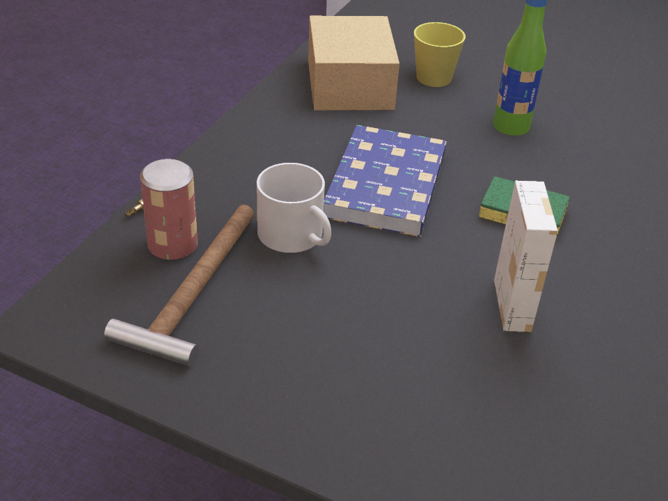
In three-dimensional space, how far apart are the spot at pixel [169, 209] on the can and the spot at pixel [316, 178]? 0.208 m.
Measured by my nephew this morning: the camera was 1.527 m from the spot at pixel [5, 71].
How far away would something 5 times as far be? 7.635 m.
